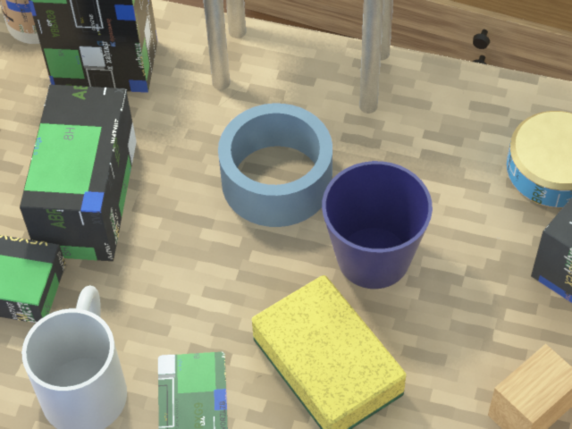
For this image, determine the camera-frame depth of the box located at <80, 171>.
approximately 1.056 m
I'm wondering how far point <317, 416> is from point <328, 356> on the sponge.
approximately 0.047 m
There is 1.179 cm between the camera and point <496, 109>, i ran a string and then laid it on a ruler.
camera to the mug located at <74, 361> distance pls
approximately 1.041 m
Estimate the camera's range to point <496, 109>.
Roughly 1.179 m. The 1.179 cm figure must have the wrong number or unit.
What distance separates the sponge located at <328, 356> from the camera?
approximately 1.004 m
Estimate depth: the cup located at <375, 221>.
approximately 1.1 m
